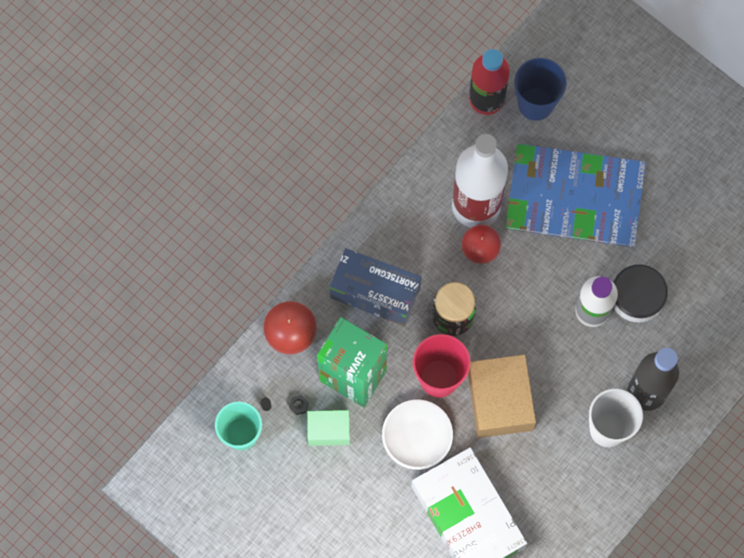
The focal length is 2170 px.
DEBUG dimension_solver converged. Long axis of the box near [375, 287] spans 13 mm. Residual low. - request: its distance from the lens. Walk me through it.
13 mm can't be right, so I'll go by the picture.
Real size ≈ 12.7 cm
Endpoints: (335, 272), (414, 302)
Size in the image = √((414 − 335)² + (302 − 272)²) = 85 px
Depth = focal length × real size ÷ size in the image = 2170 × 12.7 ÷ 85 = 324.2 cm
